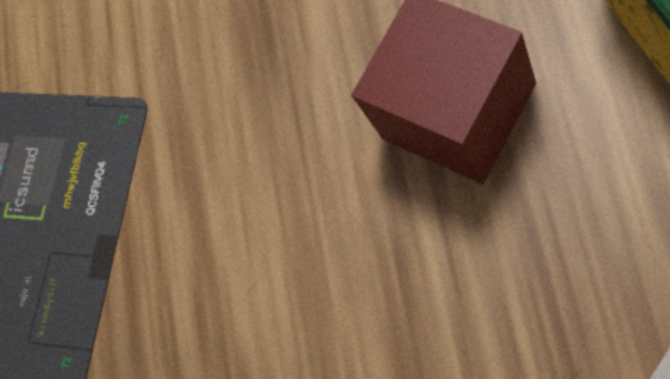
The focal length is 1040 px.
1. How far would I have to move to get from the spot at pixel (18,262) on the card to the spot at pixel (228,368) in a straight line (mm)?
Around 64 mm
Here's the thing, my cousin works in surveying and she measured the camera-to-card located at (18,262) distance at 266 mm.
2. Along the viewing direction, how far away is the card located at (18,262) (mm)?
266 mm
